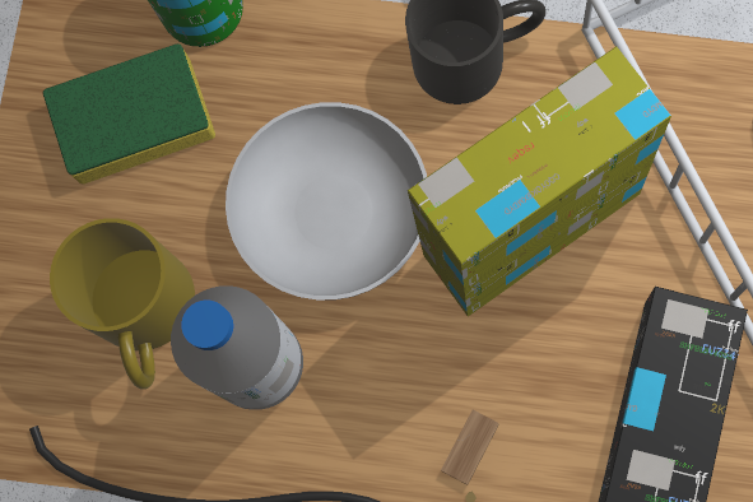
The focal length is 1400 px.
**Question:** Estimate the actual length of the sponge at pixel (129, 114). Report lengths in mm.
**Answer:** ~113 millimeters

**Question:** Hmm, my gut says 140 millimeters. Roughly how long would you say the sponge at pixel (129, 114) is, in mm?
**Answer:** ~113 millimeters

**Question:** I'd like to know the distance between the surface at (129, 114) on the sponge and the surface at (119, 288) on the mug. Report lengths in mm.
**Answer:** ~133 millimeters

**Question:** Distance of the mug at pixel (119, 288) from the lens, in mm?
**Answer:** ~1070 millimeters

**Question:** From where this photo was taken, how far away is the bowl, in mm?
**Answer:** ~1089 millimeters

